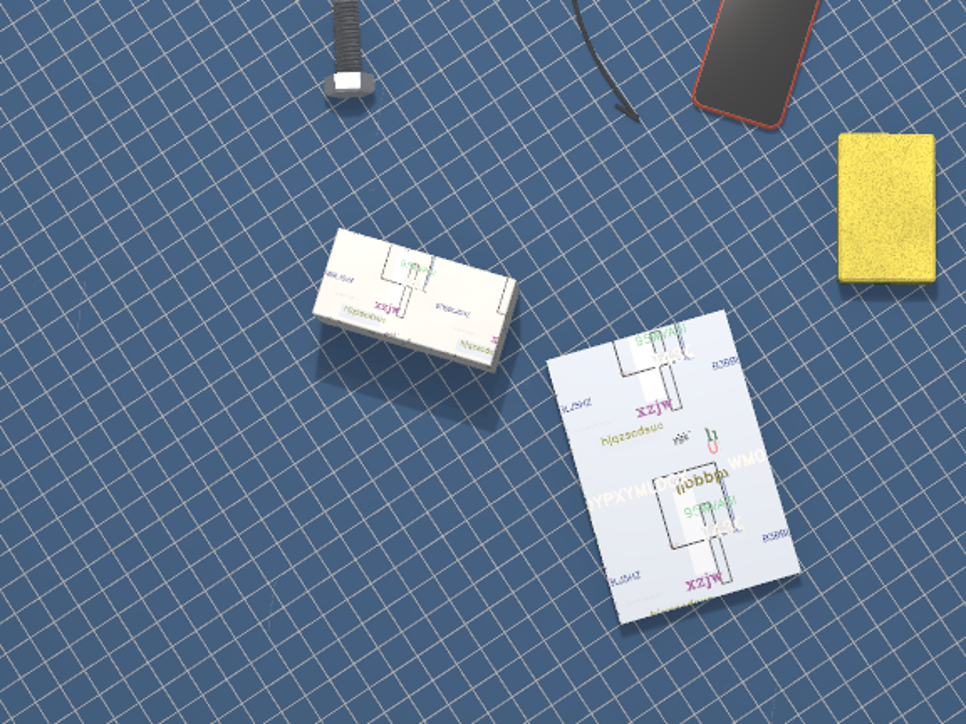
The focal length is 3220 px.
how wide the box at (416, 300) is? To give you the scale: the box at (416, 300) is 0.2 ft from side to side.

0.2 ft.

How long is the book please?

0.6 ft.

